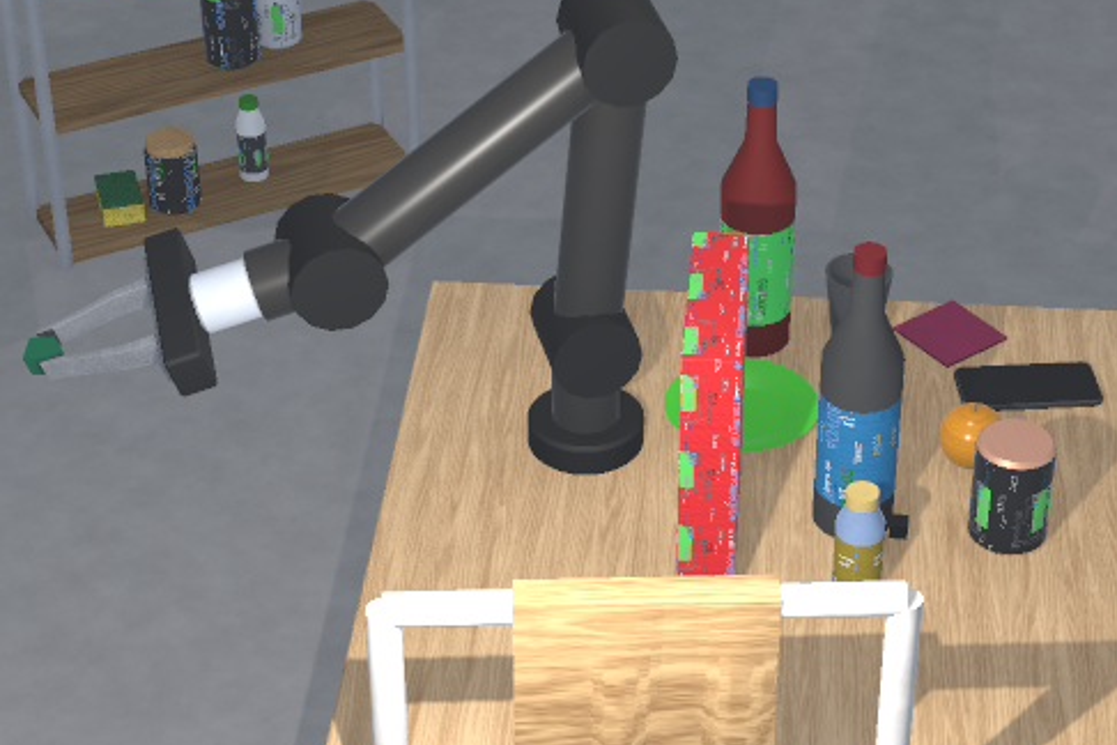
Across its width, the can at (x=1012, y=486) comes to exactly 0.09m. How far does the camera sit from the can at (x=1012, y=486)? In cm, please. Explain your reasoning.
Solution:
Physical span ~ 9.0 cm, as given
Endpoints: (974, 483), (1052, 491)
Apparent span = sqrt((1052 - 974)**2 + (491 - 483)**2) = 78 px
Focal length ~ 2660 px
Distance from the camera = focal length * physical span / apparent span = 2660 * 9.0 / 78 = 306.9 cm
